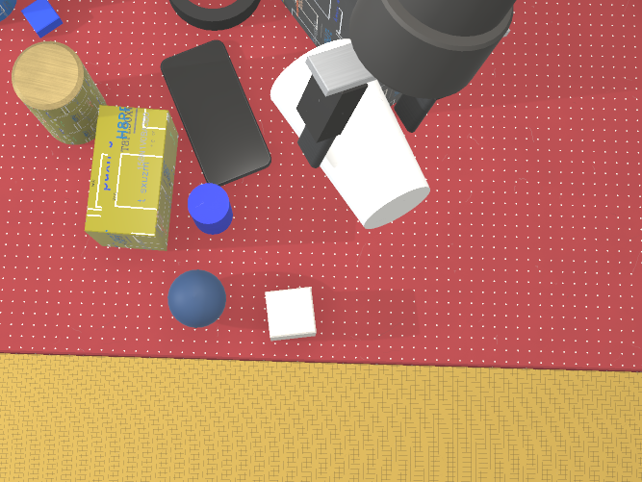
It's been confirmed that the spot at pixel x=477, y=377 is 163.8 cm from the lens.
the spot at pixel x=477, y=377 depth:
163.8 cm.
